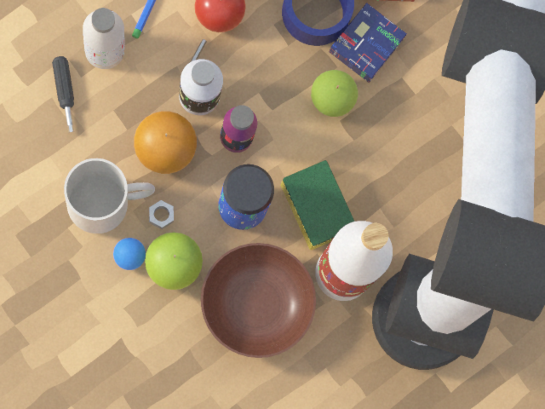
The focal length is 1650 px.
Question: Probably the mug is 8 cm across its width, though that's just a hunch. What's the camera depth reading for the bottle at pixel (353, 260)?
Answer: 201 cm

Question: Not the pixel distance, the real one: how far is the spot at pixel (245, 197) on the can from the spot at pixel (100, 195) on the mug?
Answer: 22 cm

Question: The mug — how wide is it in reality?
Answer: 9 cm

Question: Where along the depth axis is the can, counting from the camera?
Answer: 211 cm

